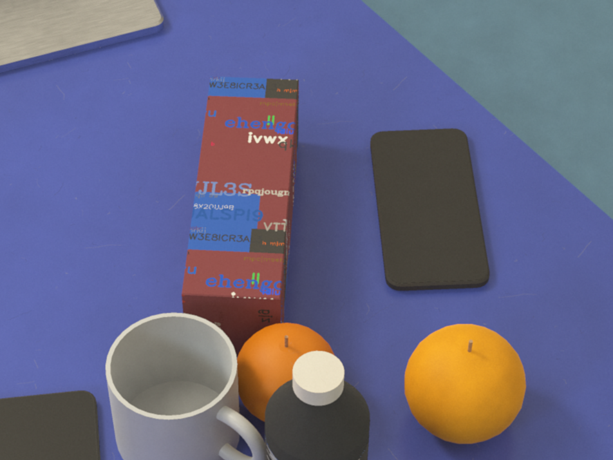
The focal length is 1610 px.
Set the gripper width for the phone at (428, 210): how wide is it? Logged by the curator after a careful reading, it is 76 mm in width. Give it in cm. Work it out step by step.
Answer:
Actual span = 7.6 cm (from the question)
No estimate is needed, so the answer is 7.6 cm.
